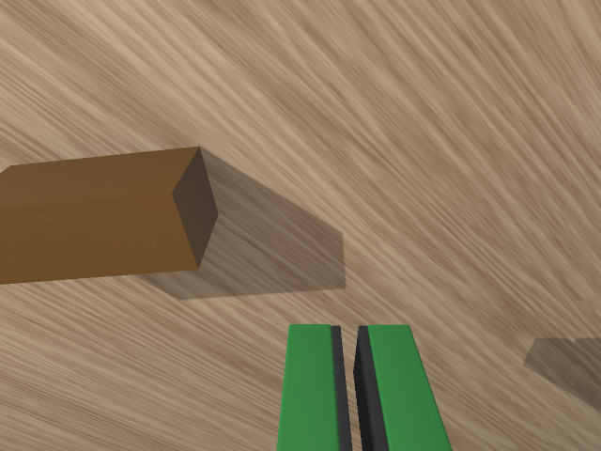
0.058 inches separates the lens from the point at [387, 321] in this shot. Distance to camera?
It looks closer to 6.8 inches, so I'd double-check that 0.058 inches.
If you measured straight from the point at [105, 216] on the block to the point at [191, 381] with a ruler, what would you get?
5 inches
